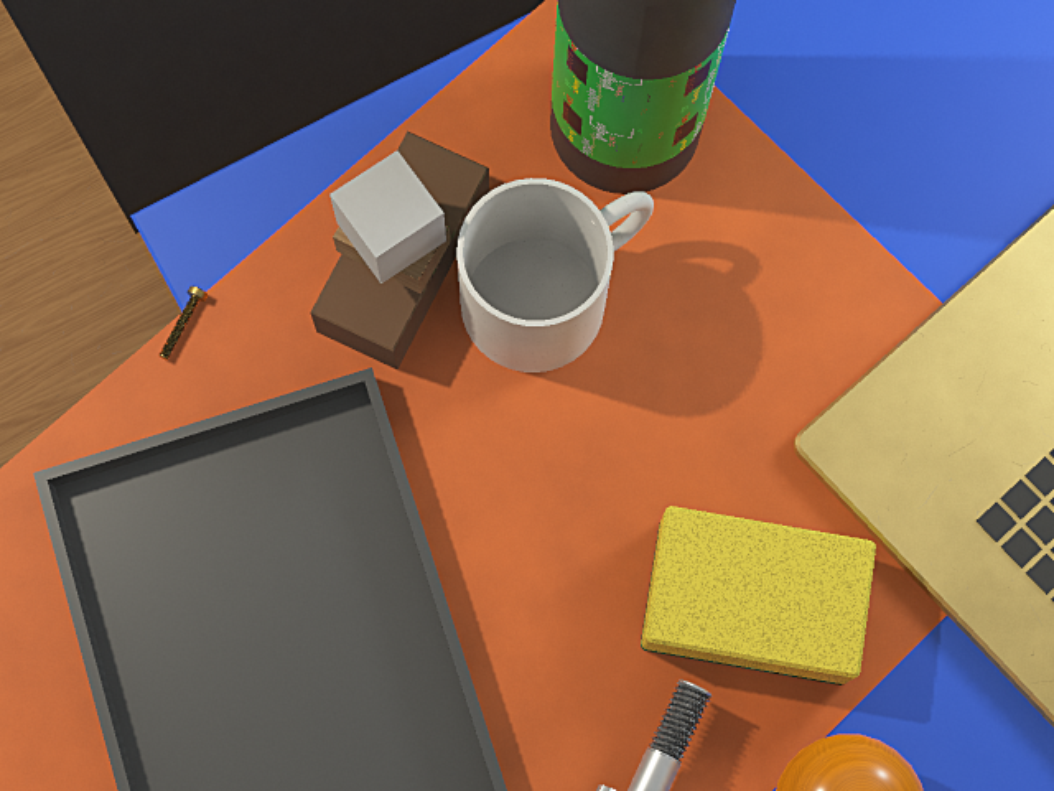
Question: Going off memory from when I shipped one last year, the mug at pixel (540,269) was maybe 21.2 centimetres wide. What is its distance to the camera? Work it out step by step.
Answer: Actual size ≈ 8.4 cm
Endpoints: (461, 228), (606, 294)
Size in the image = sqrt((606 - 461)^2 + (294 - 228)^2) = 159 px
Focal length ≈ 1800 px
Depth = focal length * actual size / size in the image = 1800 * 8.4 / 159 = 95.1 cm
